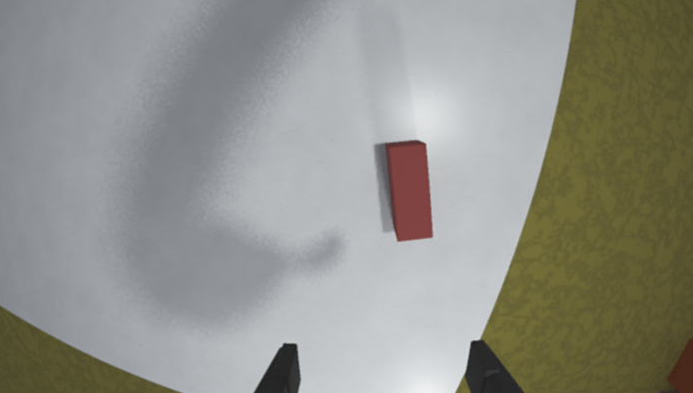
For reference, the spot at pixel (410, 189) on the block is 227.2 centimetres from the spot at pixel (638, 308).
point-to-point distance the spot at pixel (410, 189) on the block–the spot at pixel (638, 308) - 227.2 centimetres
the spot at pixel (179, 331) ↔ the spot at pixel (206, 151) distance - 30.8 centimetres
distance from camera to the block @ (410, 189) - 41.5 centimetres
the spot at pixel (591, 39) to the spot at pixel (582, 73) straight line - 19.1 centimetres
